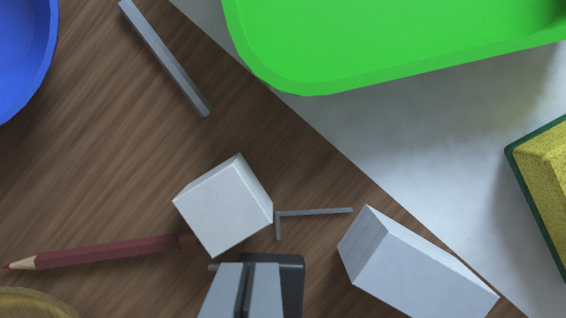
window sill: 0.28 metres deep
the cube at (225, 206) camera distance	0.158 metres.
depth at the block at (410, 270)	0.156 metres.
